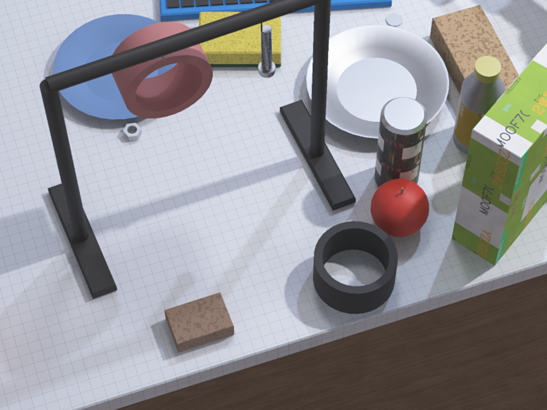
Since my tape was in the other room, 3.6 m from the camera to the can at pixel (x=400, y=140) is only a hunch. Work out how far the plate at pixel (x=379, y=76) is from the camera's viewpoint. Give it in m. Approx. 1.85 m.
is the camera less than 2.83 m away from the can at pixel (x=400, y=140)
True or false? True.
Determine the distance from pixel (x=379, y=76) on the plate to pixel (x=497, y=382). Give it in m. Approx. 0.84 m.
